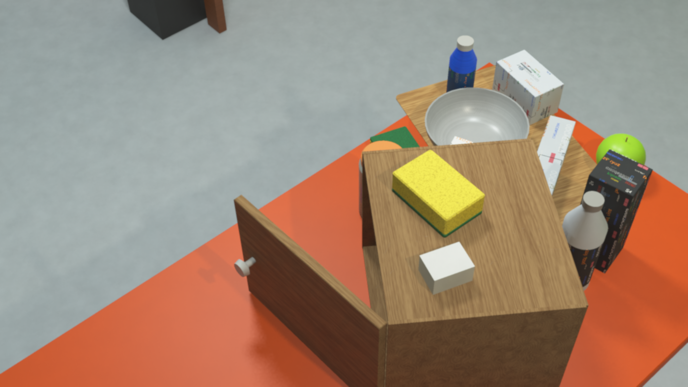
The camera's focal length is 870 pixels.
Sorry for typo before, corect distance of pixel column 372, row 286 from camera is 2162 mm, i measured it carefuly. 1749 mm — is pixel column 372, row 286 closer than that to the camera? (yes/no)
No.
